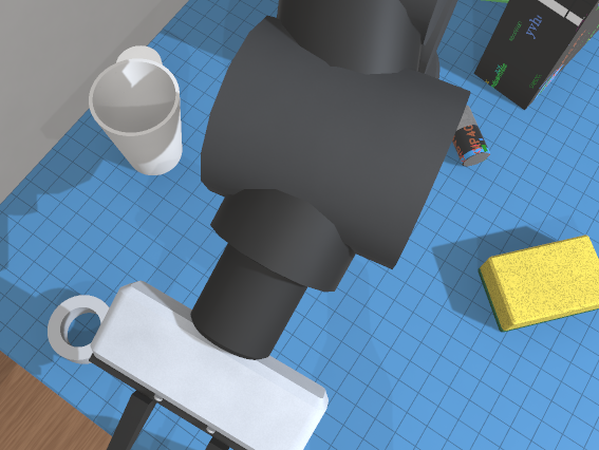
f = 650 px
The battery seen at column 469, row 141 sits 57.3 cm from the camera.
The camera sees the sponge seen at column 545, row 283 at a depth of 51.8 cm.
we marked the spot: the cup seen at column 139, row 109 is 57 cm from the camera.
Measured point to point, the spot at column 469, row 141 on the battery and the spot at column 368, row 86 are 29.8 cm apart.
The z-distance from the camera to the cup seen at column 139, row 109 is 57 cm.
